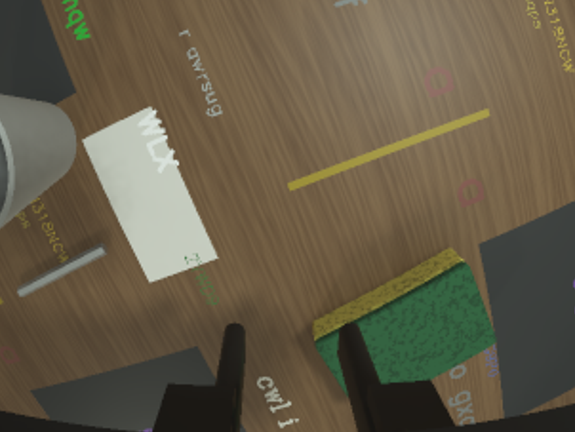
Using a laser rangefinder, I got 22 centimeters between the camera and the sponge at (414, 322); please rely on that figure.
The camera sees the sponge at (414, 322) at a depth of 22 centimeters.
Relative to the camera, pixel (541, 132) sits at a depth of 22 centimeters.
